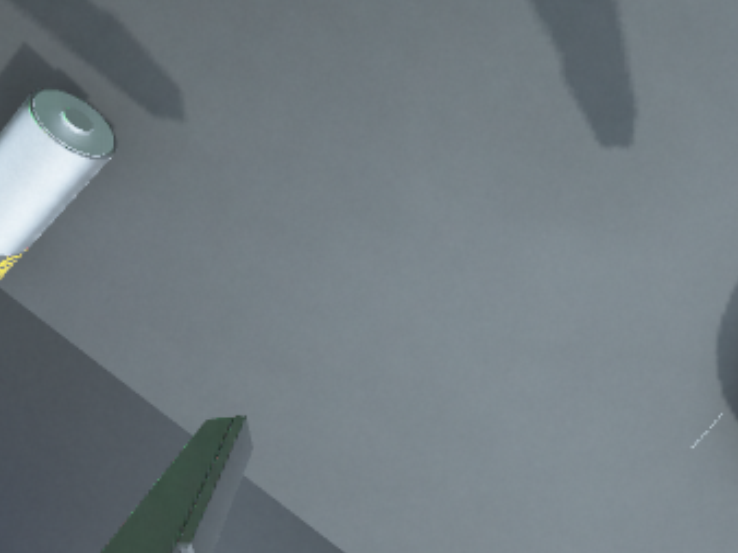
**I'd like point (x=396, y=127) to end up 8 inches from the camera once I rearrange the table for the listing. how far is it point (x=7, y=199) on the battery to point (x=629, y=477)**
7.7 inches.

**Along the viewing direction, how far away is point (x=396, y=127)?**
6.4 inches.

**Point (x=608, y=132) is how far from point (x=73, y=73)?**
5.2 inches.

